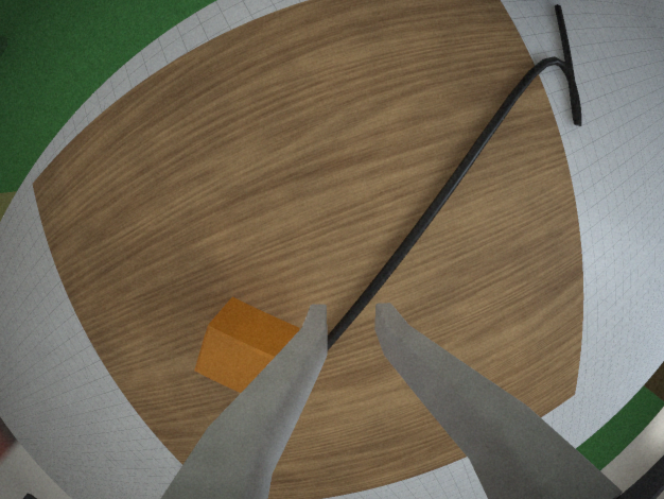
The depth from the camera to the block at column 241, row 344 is 0.118 m.
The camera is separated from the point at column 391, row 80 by 0.131 m.
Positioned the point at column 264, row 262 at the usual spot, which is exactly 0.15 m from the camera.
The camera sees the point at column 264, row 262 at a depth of 0.15 m.
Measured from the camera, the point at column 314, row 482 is 0.191 m away.
